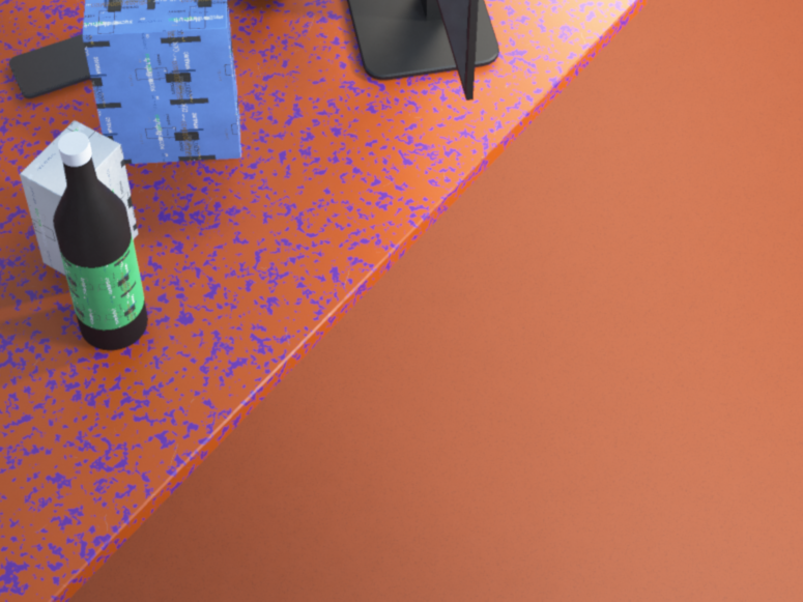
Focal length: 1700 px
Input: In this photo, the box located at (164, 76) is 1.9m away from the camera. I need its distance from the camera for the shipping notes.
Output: 1.9m
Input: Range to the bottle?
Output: 1.7m
